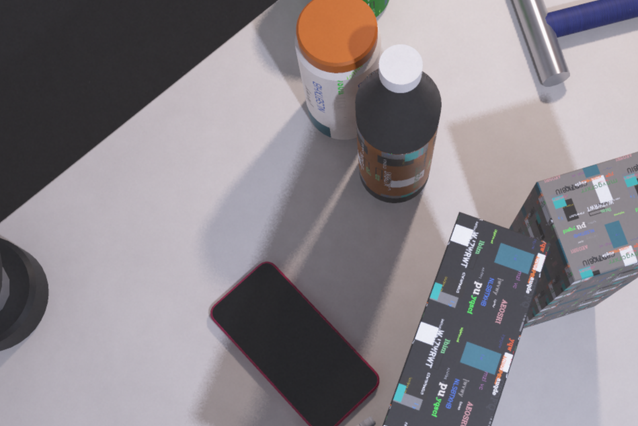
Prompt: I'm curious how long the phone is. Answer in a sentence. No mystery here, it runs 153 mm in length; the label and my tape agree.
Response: The overall length of the phone works out to 153 mm.

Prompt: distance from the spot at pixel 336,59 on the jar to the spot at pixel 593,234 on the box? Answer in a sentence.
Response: The segment joining the spot at pixel 336,59 on the jar and the spot at pixel 593,234 on the box has a length of 240 mm.

